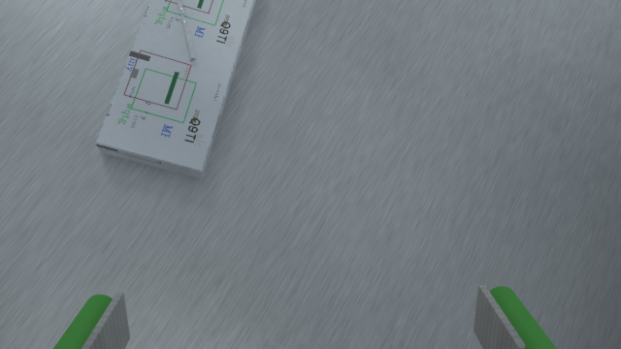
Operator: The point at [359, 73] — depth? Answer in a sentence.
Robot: It's about 41 cm away.
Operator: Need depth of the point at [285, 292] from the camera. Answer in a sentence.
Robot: The camera is 35.1 cm from the point at [285, 292].
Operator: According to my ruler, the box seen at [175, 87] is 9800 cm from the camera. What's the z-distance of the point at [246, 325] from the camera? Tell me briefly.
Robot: Roughly 34 cm from the viewpoint.
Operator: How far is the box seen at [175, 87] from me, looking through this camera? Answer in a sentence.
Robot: That 9800 cm doesn't fit this picture. I'd estimate 35.4 cm.
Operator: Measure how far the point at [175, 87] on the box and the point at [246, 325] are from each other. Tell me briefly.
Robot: Close to 17.2 cm.
